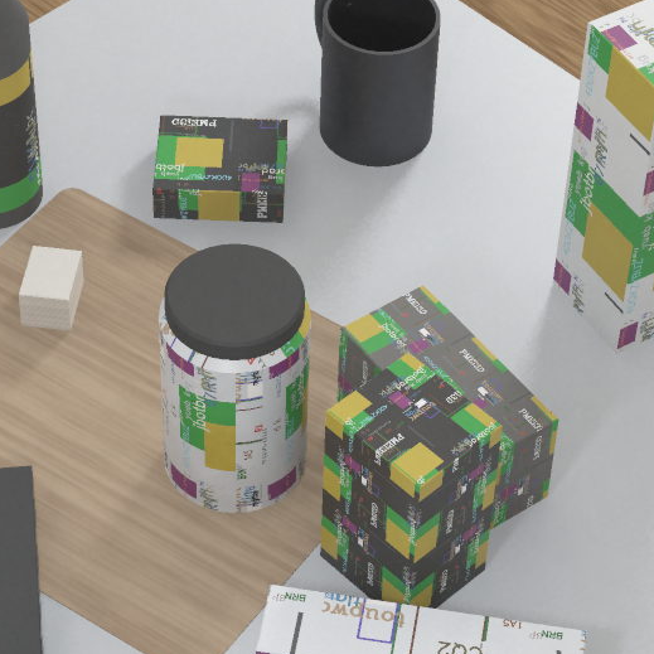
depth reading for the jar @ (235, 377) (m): 1.38
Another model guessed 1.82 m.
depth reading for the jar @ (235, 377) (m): 1.38
